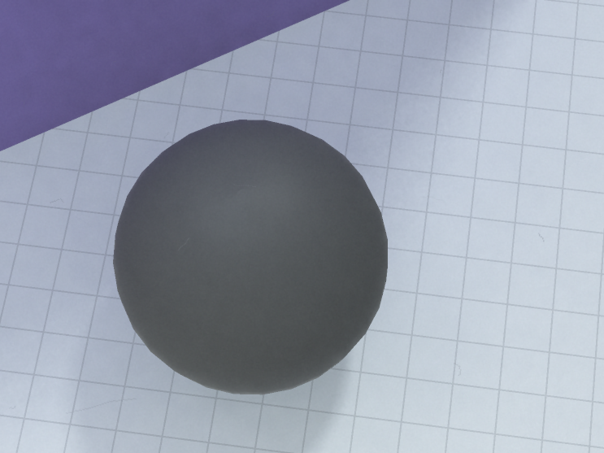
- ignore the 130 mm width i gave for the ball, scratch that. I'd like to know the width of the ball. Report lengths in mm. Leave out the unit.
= 64
